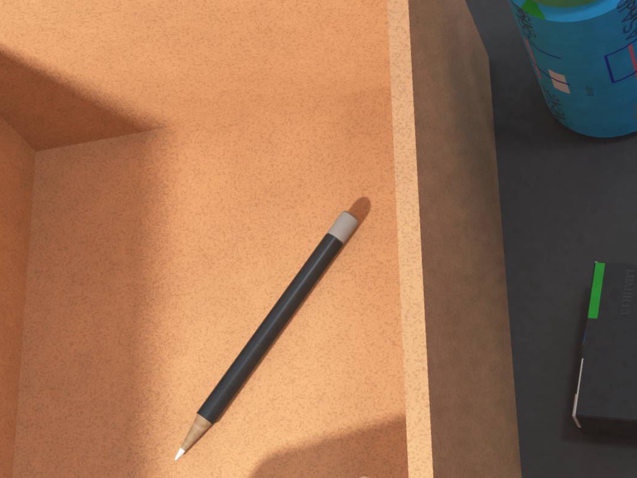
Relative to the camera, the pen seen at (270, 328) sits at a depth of 29.5 in.
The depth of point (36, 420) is 30.7 in.
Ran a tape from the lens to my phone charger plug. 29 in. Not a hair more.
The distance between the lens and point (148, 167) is 32.4 in.
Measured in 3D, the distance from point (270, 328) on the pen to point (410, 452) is 8.9 in.
